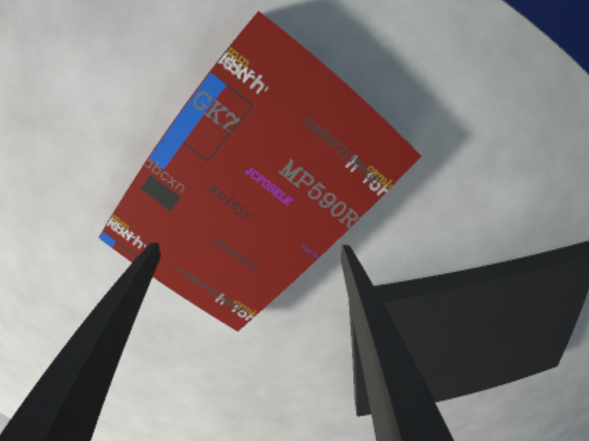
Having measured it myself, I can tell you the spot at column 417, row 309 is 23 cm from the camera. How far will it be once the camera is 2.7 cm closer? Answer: 20.3 cm
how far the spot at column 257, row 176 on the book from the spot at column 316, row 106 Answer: ~4.7 cm
